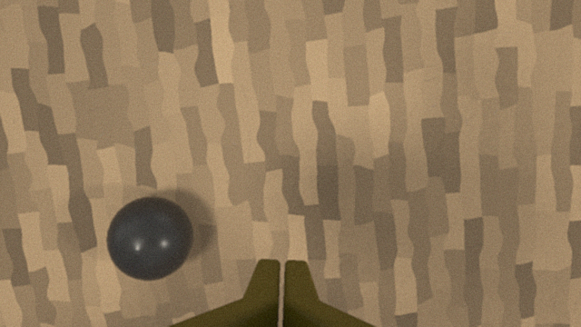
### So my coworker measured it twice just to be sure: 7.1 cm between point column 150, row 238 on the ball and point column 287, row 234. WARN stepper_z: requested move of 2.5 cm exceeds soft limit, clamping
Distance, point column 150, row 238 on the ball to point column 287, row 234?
7.1 cm

